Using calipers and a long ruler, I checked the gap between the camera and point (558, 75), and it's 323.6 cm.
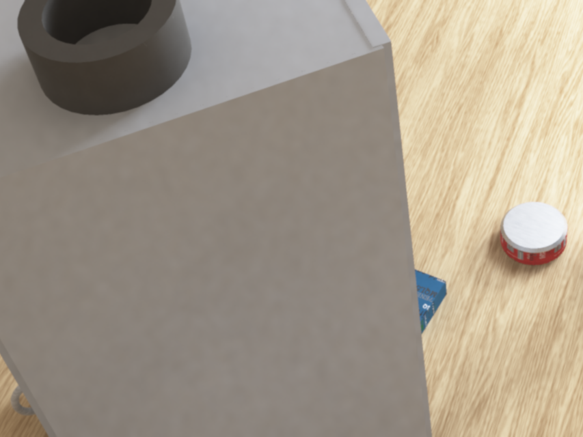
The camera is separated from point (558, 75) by 323.6 cm.
